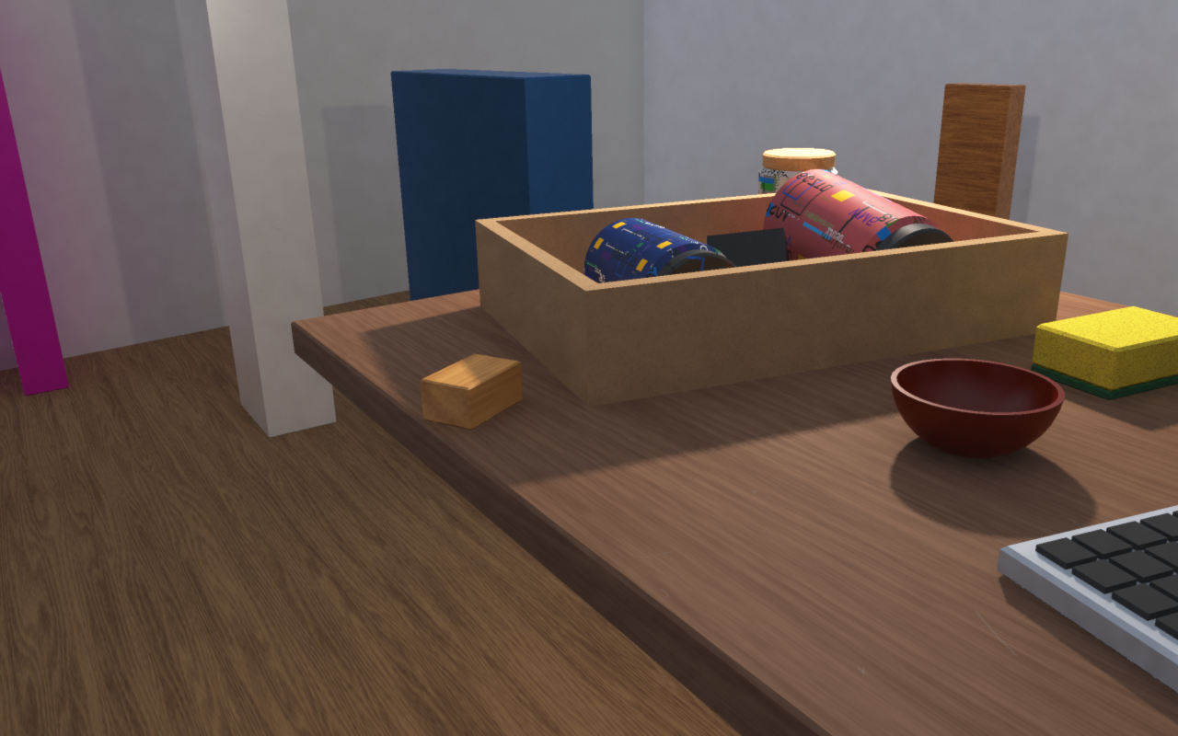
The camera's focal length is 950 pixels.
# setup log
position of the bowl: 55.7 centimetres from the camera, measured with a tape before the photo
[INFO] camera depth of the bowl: 55.7 centimetres.
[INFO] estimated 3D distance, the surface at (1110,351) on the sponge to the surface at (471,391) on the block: 38.8 centimetres.
